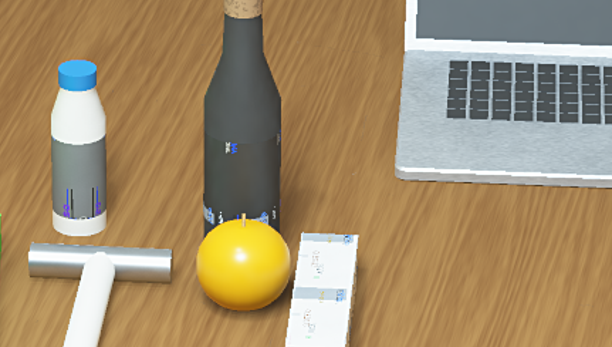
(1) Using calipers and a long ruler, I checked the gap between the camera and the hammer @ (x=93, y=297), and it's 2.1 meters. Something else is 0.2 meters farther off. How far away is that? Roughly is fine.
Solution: 2.3 meters.
